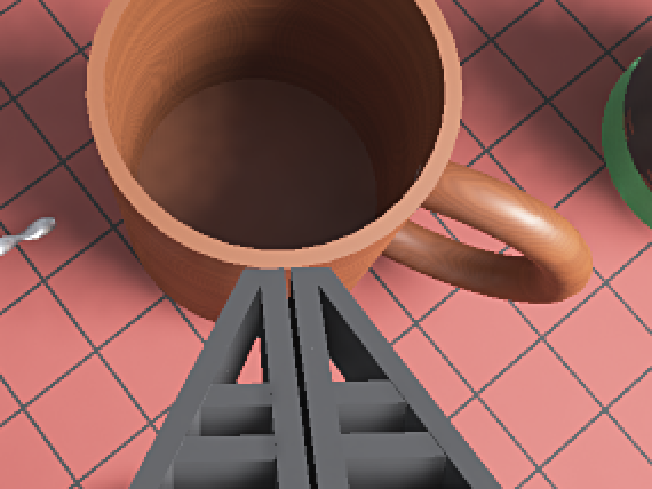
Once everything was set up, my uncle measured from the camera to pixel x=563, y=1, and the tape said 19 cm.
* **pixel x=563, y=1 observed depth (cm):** 19
